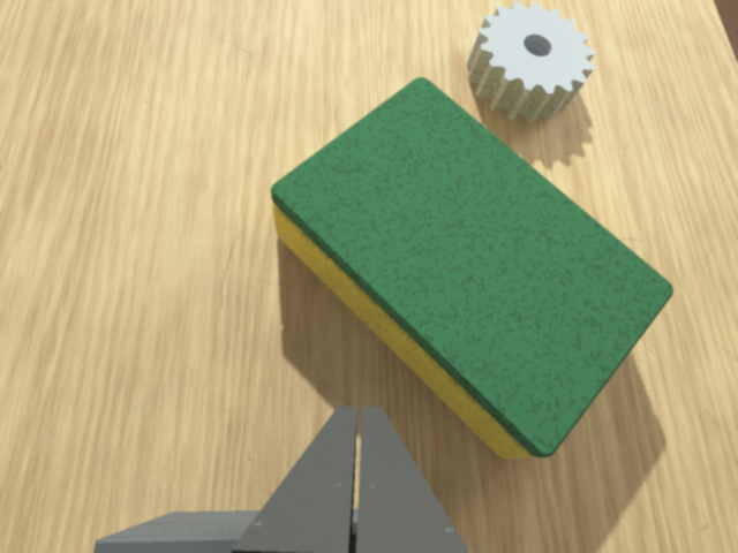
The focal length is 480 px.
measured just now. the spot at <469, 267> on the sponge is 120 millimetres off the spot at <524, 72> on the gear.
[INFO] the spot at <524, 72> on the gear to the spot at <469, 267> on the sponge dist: 120 millimetres
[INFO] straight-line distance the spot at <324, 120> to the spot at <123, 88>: 96 millimetres
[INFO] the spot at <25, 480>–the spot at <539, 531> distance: 184 millimetres
